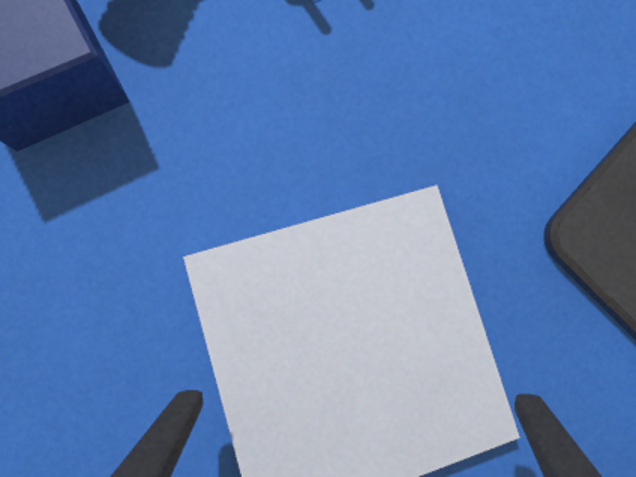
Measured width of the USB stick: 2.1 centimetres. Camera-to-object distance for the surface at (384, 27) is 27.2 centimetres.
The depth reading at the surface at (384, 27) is 27.2 centimetres.
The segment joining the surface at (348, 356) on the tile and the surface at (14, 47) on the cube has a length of 17.1 centimetres.
